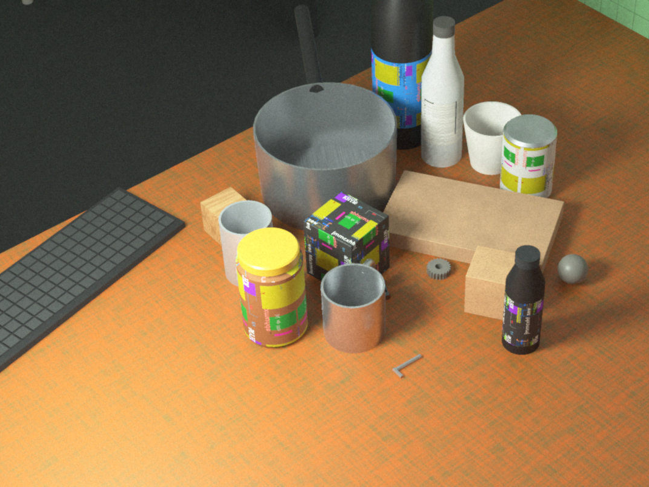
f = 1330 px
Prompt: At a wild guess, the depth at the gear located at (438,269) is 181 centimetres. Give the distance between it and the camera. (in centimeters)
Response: About 177 centimetres.

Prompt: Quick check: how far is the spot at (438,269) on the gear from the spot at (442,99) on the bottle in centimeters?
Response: About 25 centimetres.

